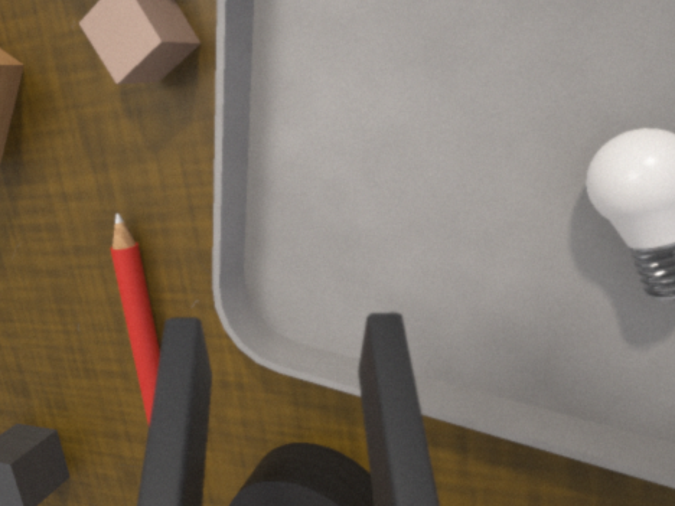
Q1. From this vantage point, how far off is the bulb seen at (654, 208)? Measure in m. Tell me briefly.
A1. I'd estimate 0.129 m.

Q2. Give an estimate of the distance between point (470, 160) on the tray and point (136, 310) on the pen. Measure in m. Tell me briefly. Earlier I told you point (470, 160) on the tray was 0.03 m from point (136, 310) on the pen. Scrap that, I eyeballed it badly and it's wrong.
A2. About 0.132 m.

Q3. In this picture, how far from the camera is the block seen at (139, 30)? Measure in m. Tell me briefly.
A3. Looks like 0.16 m.

